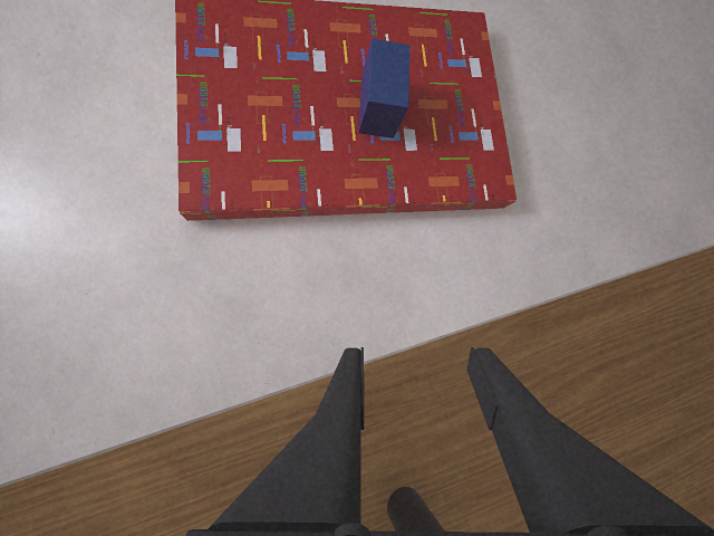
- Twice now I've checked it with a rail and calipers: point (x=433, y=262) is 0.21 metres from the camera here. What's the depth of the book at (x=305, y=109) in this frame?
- It's 0.197 metres away.
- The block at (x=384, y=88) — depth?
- The camera is 0.174 metres from the block at (x=384, y=88).
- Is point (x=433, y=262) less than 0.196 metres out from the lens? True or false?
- False
